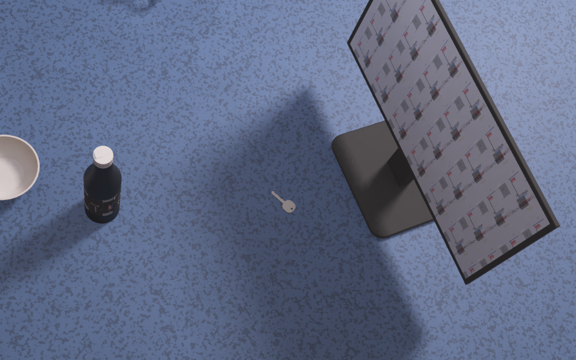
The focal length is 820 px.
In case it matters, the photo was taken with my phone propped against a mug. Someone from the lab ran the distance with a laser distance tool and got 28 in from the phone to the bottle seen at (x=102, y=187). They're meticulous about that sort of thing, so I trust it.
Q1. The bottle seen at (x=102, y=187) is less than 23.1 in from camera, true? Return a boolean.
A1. False

